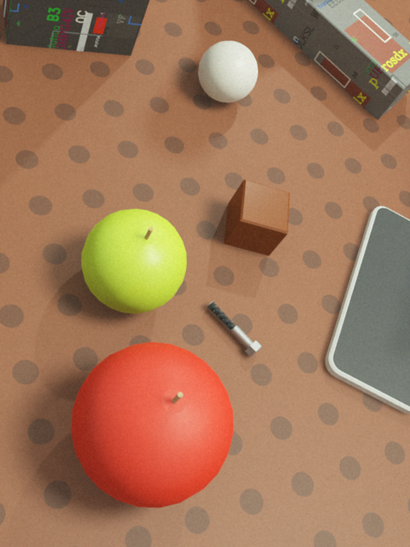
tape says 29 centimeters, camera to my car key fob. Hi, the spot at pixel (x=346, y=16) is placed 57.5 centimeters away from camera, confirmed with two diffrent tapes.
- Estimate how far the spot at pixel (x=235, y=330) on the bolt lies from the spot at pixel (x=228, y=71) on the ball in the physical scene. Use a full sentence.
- Taking depth into account, the spot at pixel (x=228, y=71) on the ball and the spot at pixel (x=235, y=330) on the bolt are 18.4 centimeters apart.
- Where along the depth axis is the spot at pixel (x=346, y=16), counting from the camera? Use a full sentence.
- Measured from the camera, the spot at pixel (x=346, y=16) is 57.5 centimeters away.
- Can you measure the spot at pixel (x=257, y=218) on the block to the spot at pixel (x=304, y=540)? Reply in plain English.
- Straight-line distance, the spot at pixel (x=257, y=218) on the block to the spot at pixel (x=304, y=540): 19.4 centimeters.
